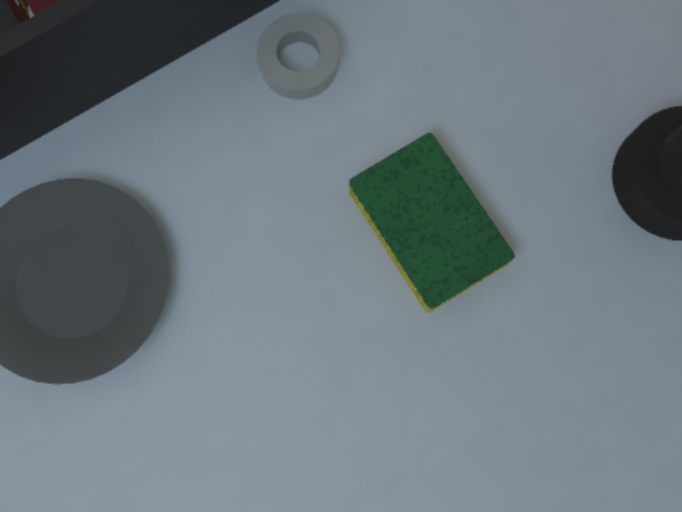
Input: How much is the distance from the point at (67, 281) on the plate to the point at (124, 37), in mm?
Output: Somewhere around 177mm.
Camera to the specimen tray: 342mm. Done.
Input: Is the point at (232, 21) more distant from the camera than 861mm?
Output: No
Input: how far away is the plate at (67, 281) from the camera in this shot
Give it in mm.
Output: 587mm.
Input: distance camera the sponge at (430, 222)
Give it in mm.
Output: Maybe 572mm.
